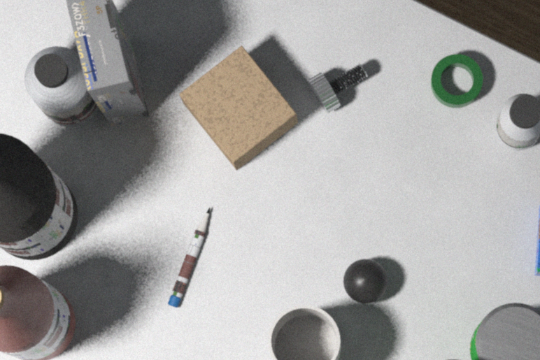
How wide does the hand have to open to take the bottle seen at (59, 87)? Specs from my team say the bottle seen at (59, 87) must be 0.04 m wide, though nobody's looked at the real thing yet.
0.05 m
